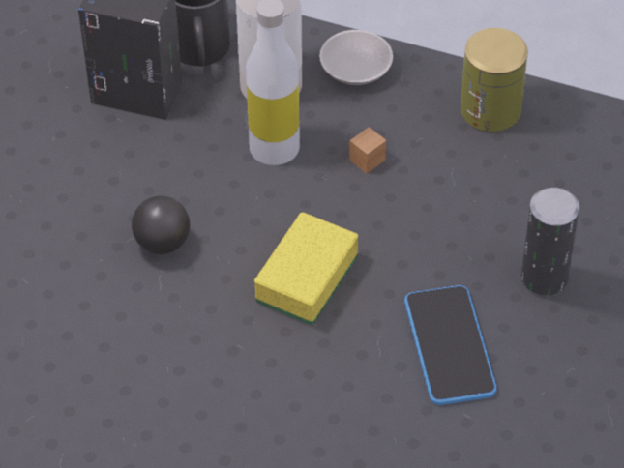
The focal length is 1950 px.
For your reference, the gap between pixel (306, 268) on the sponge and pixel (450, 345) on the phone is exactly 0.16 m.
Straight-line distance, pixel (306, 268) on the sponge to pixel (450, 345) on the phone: 0.16 m.
